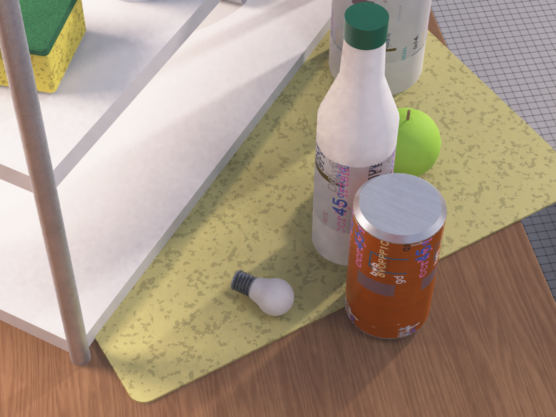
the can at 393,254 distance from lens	801 millimetres.
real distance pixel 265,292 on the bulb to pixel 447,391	154 millimetres.
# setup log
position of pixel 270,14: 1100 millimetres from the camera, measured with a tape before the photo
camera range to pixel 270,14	1100 millimetres.
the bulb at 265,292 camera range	867 millimetres.
